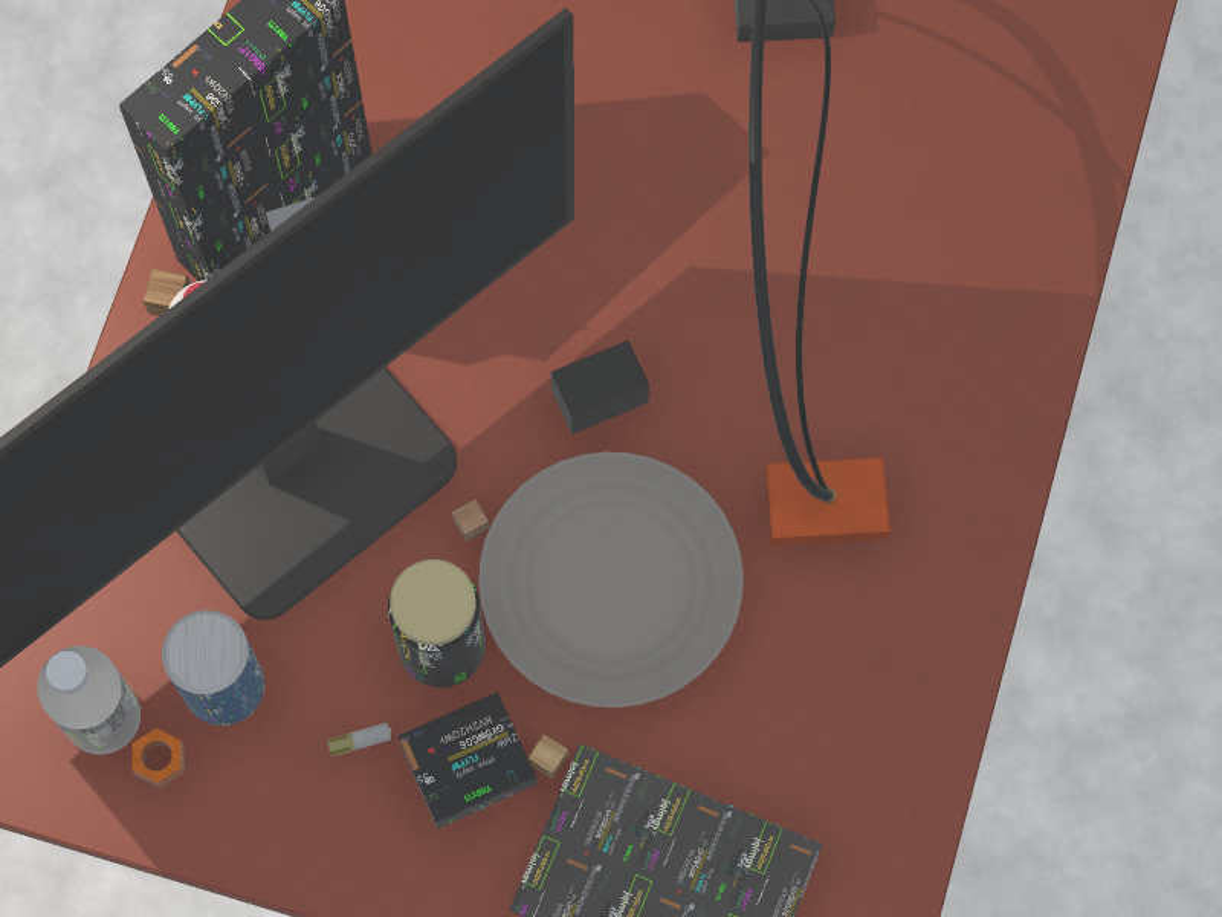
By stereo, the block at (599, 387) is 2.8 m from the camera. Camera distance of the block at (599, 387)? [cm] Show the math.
Depth: about 280.0 cm (your figure)
Answer: 280.0 cm
